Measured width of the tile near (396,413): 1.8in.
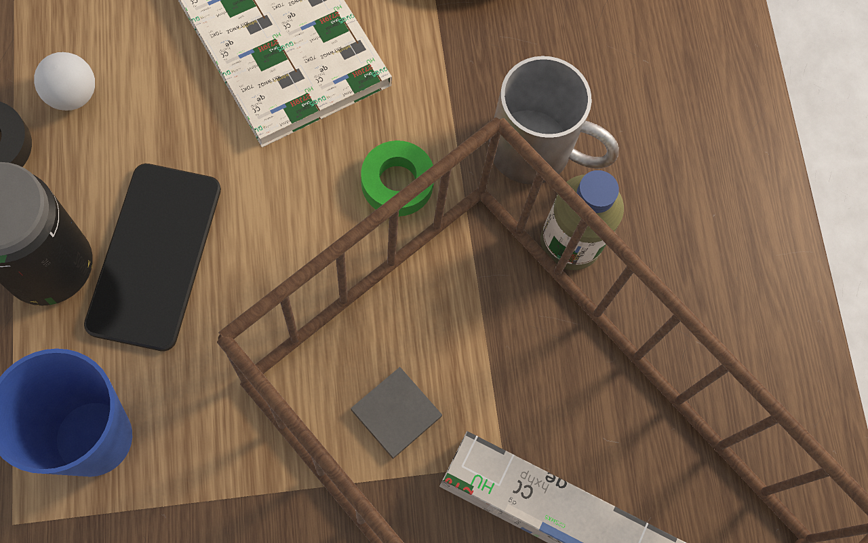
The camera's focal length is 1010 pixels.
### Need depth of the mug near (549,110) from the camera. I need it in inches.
Measured from the camera, the mug near (549,110) is 31.3in away.

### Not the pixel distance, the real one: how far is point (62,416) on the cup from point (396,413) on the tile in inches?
As the crow flies, point (62,416) on the cup to point (396,413) on the tile is 9.1in.

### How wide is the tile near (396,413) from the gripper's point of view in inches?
The tile near (396,413) has a width of 1.8in.

